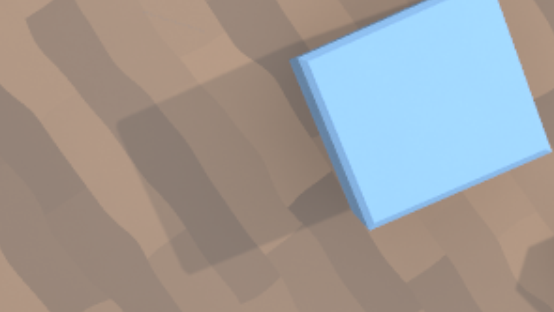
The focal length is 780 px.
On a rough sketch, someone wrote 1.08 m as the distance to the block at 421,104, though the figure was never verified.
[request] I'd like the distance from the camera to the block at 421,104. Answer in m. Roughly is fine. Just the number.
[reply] 0.16
